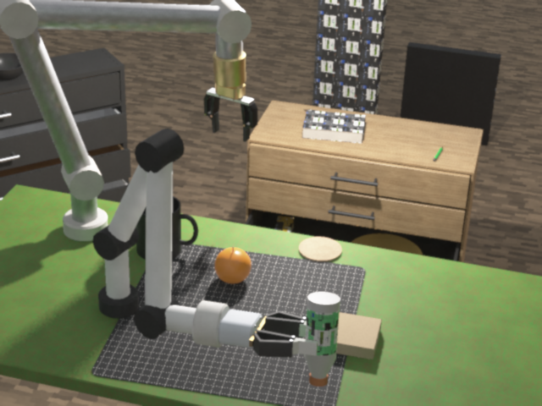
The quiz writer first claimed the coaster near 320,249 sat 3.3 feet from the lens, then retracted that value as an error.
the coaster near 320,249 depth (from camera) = 7.1 feet
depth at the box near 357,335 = 6.3 feet
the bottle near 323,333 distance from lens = 5.6 feet
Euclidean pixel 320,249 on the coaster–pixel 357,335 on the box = 1 foot
